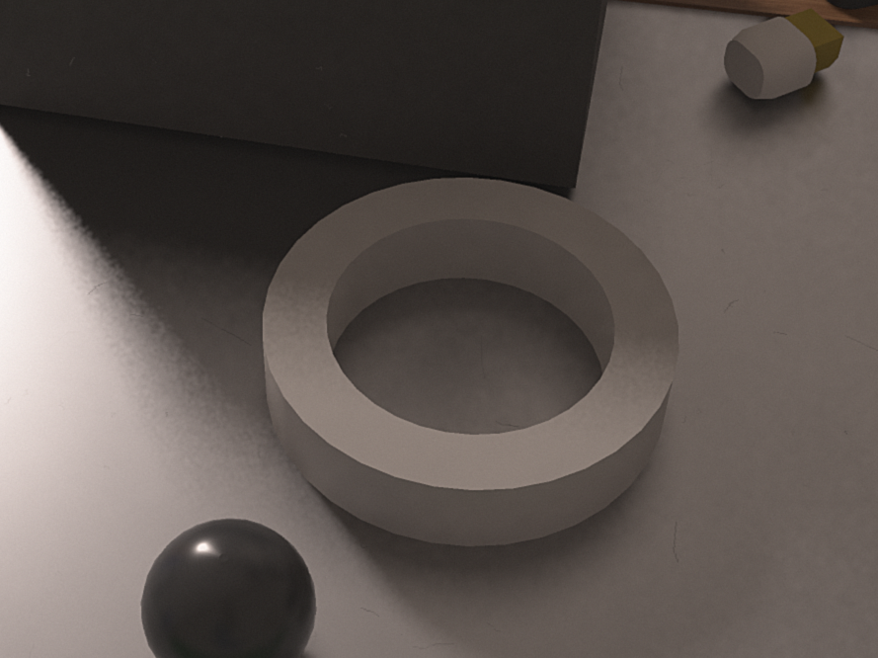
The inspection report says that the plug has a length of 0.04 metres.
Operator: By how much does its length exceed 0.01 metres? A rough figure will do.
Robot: Going by the figure you gave, it's 0.03 metres.
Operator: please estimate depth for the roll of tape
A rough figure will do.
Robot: The roll of tape sits 0.4 metres from the camera.
